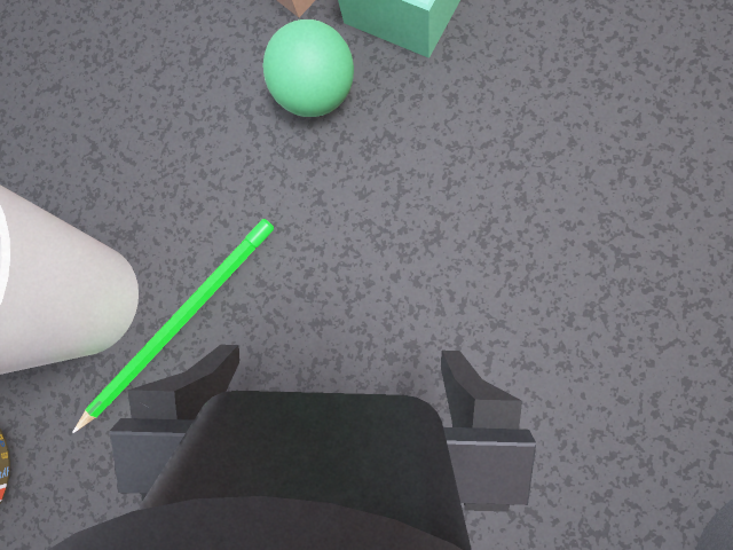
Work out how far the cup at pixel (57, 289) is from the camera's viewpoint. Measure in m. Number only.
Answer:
0.183
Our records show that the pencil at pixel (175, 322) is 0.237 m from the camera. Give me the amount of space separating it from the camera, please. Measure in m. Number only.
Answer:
0.237
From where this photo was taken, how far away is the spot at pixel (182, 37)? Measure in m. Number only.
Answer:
0.269
